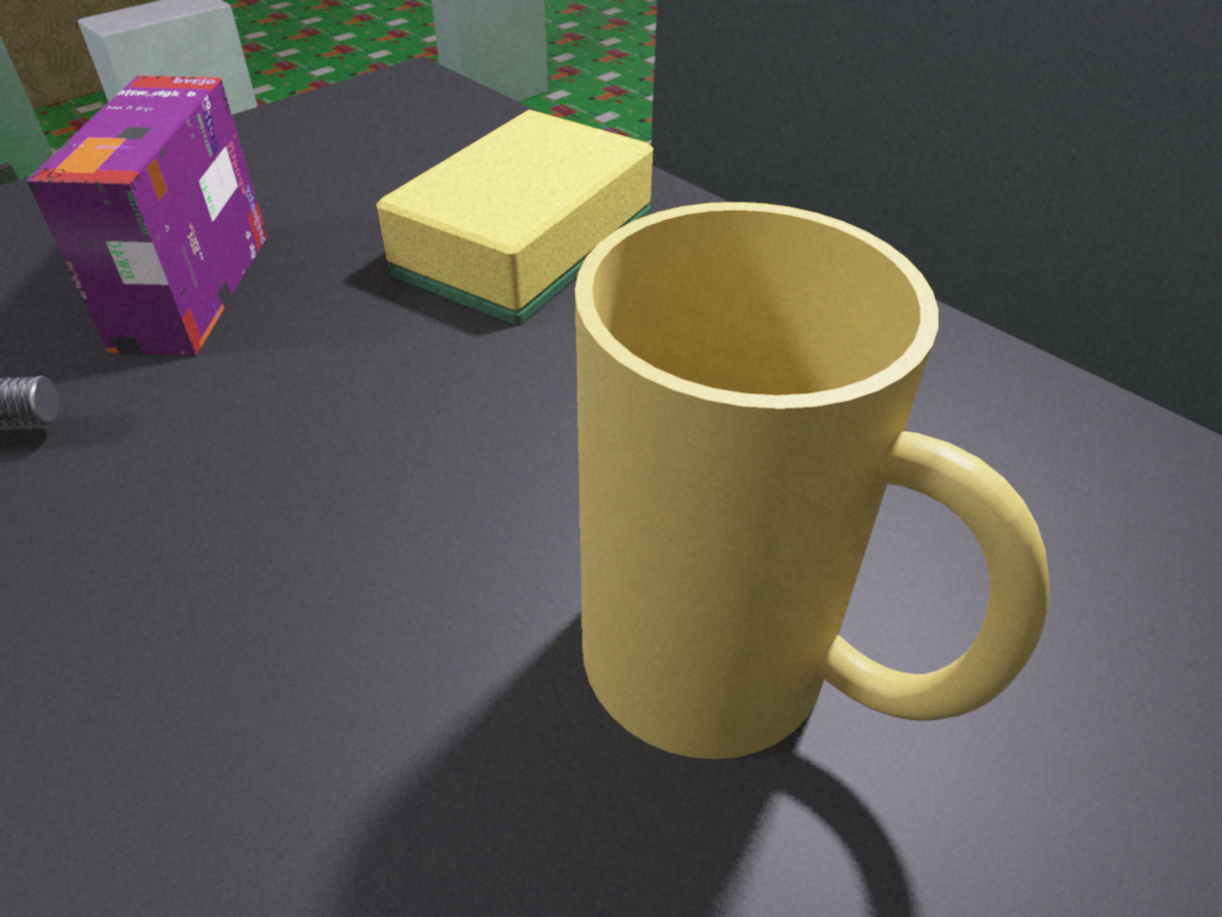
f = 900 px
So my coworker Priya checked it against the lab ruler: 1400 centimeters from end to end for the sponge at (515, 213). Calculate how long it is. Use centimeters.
I think there's been a mix-up: it looks like 12 centimeters, not 1400 centimeters.

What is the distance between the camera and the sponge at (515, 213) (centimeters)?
34 centimeters

